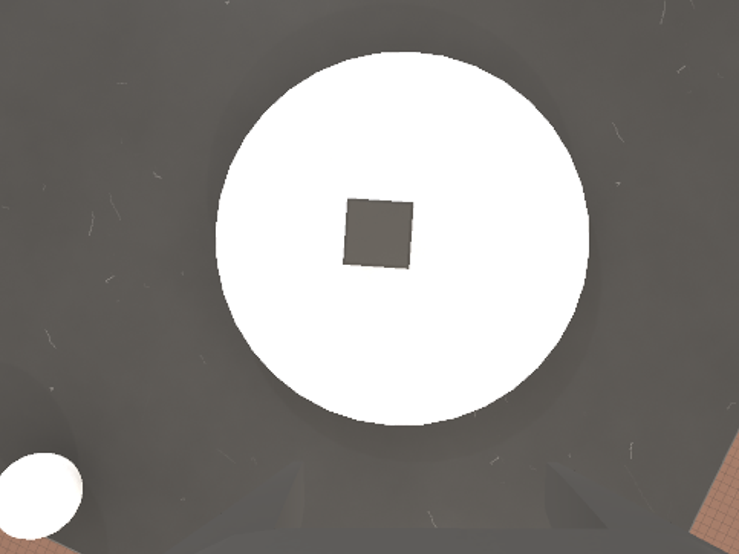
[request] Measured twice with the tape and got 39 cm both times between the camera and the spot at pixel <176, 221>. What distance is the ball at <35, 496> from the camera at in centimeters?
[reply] About 35.6 cm
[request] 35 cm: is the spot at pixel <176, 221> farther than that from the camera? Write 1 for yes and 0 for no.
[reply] 1
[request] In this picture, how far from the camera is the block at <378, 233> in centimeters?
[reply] About 34.3 cm
